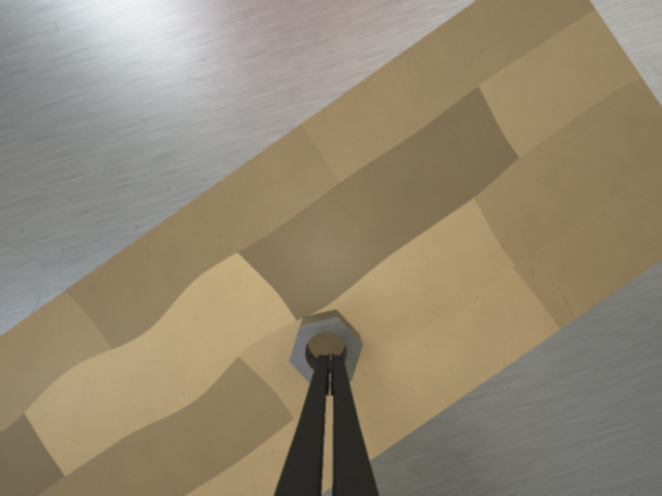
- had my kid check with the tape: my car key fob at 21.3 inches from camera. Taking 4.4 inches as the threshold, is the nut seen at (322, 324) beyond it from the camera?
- yes
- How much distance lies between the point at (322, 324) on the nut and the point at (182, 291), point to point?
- ~3.7 inches
